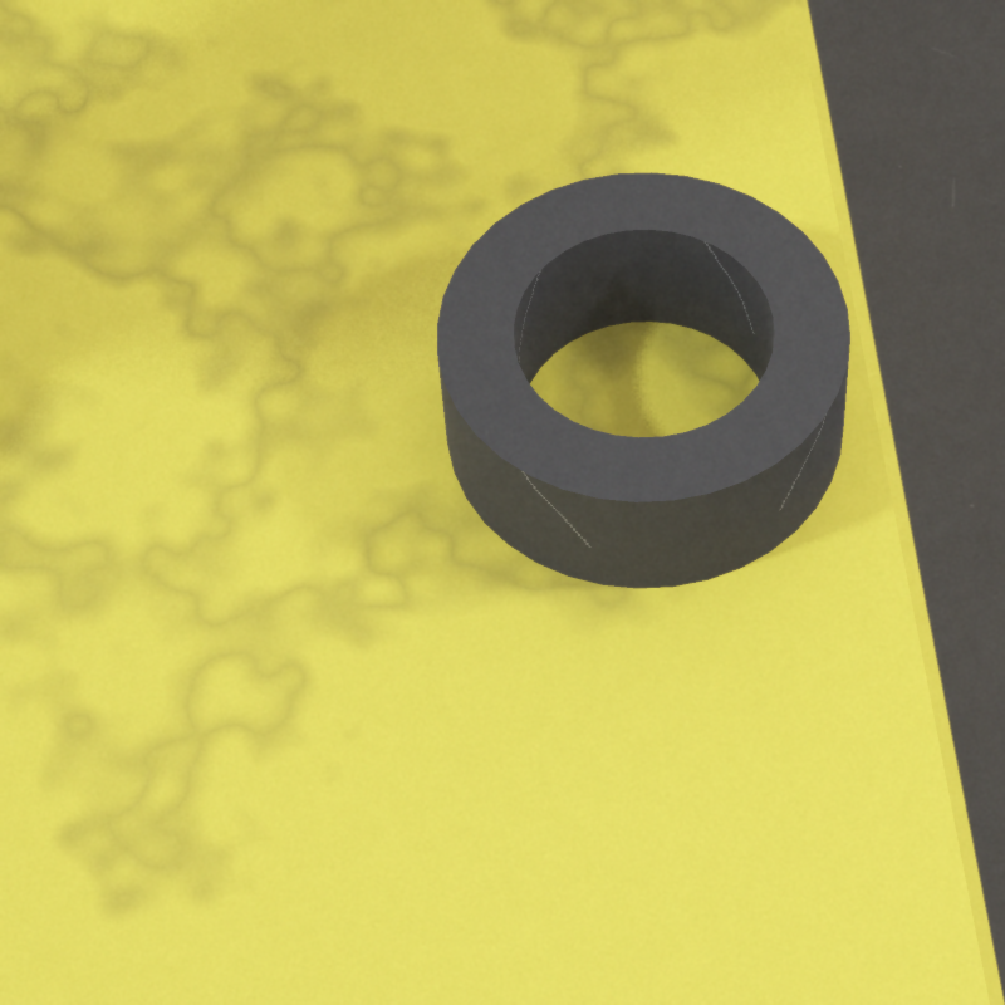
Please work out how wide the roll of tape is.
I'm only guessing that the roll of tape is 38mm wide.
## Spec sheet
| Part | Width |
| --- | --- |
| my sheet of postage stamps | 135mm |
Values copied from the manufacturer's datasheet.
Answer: 49mm.
